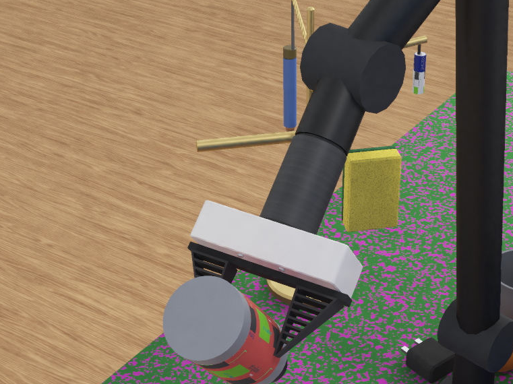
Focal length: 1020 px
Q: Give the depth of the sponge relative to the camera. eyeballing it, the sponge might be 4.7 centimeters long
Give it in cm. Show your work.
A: Real span ≈ 8.9 cm
Opposite edges: (370, 229), (372, 147)
Span in the image = √((372 − 370)² + (229 − 147)²) = 82 px
Depth = focal length × real span / span in the image = 1020 × 8.9 / 82 = 110.7 cm
